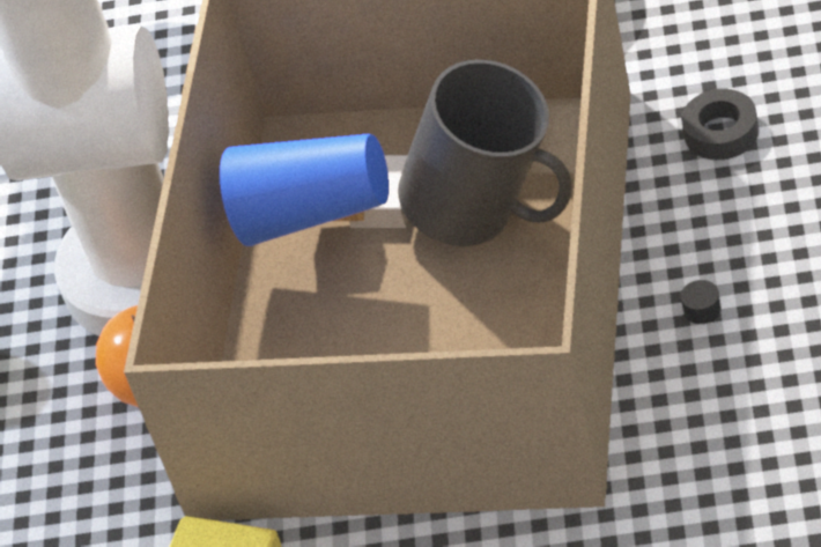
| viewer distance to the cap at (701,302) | 2 meters |
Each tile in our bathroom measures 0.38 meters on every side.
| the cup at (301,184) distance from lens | 2 meters |
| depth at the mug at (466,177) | 2.01 meters |
